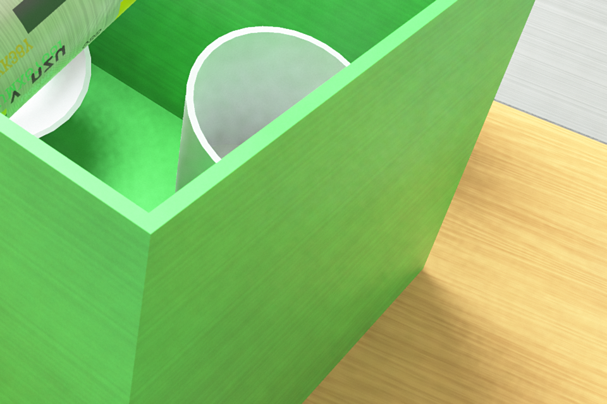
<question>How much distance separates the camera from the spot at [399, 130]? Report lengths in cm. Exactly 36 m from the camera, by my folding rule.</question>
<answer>It looks closer to 36 centimetres, so I'd double-check that 36 m.</answer>
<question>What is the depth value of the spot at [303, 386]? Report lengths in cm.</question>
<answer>45 centimetres</answer>
